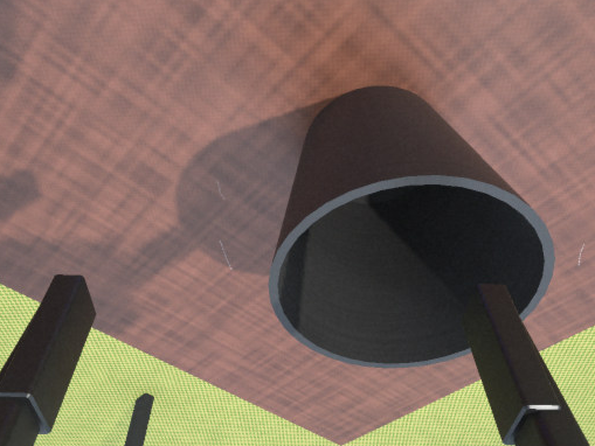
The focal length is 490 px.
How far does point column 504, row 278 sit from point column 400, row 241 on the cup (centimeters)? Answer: 5.3 centimeters
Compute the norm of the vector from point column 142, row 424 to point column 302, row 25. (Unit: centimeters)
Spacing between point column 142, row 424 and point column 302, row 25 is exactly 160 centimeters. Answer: 160 centimeters
